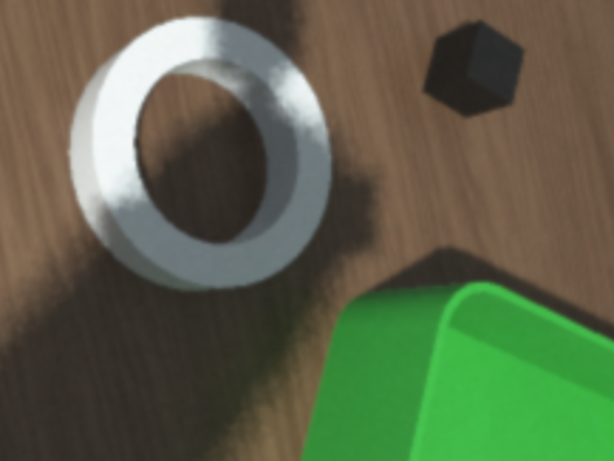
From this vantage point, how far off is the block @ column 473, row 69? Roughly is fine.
46 cm
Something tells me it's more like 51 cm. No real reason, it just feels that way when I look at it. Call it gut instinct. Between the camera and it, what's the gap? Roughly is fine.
46 cm
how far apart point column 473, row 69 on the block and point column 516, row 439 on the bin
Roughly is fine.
18 cm
